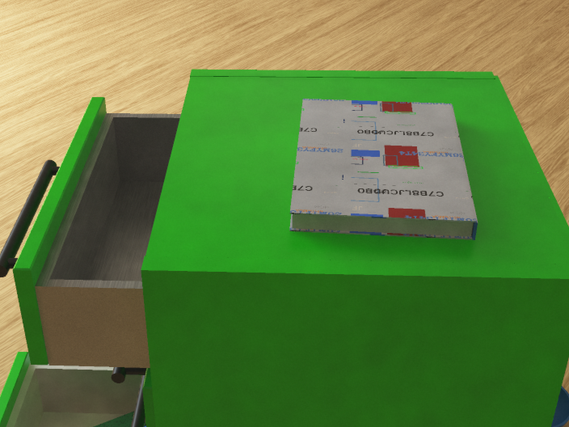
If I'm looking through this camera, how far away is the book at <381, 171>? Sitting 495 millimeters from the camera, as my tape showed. 495 millimeters
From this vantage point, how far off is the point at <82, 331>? 478 millimeters
